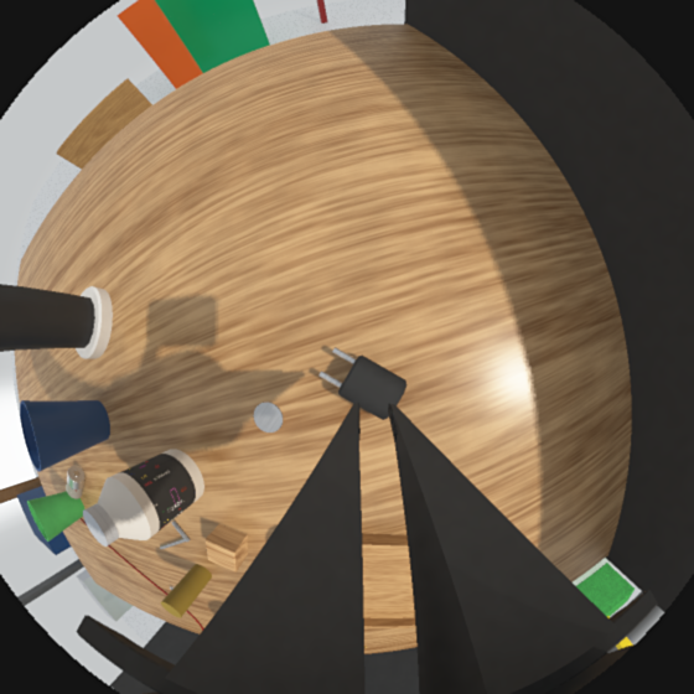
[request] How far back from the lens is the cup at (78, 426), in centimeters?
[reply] 16
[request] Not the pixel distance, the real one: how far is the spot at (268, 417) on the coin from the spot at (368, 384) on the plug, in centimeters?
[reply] 8.6
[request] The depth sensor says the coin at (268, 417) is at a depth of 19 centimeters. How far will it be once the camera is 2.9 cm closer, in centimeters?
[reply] 16.1
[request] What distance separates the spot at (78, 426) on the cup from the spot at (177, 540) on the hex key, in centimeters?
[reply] 17.2
